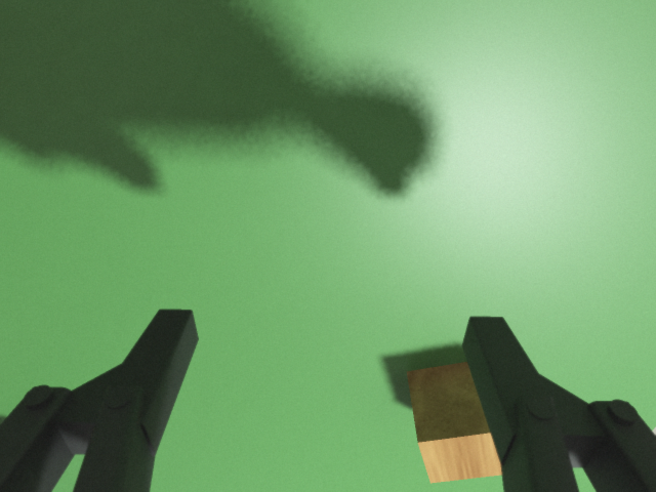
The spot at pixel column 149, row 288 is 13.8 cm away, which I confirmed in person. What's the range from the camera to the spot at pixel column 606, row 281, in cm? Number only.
13.2
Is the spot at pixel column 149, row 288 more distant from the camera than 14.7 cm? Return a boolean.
false
